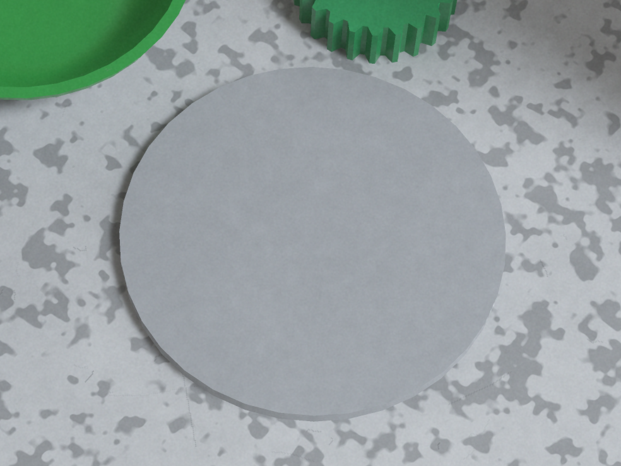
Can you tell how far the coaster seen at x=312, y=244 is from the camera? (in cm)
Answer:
The coaster seen at x=312, y=244 sits about 42.6 cm away.
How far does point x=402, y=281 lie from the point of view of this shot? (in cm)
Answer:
The depth is 42.3 cm.
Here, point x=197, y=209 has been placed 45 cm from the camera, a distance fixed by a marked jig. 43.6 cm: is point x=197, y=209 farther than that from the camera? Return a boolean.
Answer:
true
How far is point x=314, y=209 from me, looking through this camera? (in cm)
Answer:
Depth: 45.1 cm.
